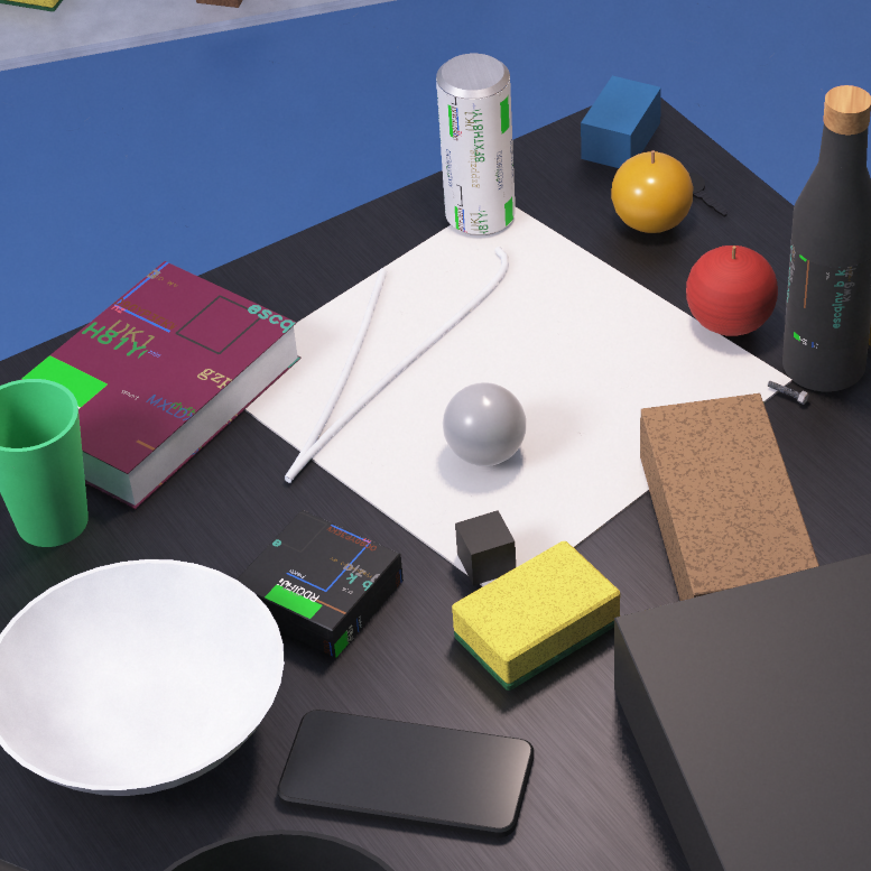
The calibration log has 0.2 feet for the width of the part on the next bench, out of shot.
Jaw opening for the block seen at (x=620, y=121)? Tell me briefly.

About 0.2 feet.

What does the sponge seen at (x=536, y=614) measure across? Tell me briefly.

Approximately 0.2 feet.

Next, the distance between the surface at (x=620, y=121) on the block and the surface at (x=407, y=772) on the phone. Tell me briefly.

They're about 2 feet apart.

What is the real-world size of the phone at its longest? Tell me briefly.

Around 0.5 feet, longest side.

